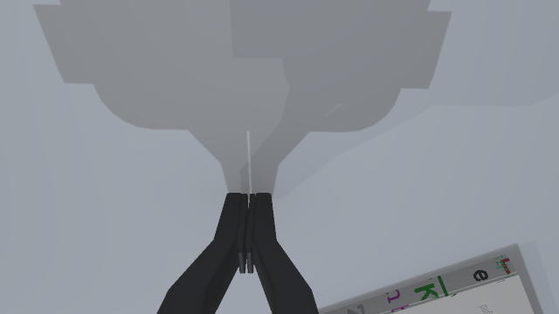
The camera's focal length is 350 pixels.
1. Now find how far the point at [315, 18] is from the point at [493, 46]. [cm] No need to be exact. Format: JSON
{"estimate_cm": 5}
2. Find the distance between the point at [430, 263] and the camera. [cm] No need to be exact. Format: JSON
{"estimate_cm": 16}
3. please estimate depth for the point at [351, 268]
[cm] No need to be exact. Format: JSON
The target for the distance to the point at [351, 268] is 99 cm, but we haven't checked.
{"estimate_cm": 16}
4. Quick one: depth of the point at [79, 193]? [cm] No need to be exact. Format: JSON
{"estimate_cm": 14}
